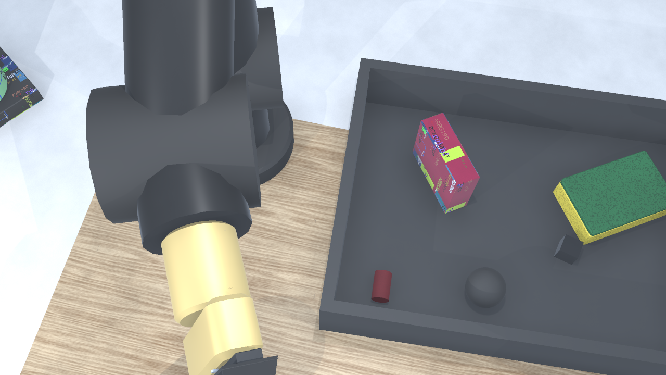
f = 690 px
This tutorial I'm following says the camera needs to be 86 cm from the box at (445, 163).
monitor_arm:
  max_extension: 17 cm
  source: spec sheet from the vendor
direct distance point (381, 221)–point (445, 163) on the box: 10 cm
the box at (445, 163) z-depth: 73 cm
